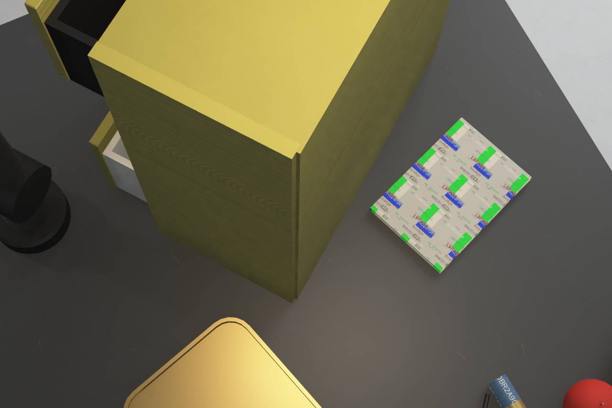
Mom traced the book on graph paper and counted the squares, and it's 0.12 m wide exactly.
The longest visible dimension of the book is 0.18 m.
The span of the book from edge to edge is 0.12 m.
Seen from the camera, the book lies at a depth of 1.29 m.
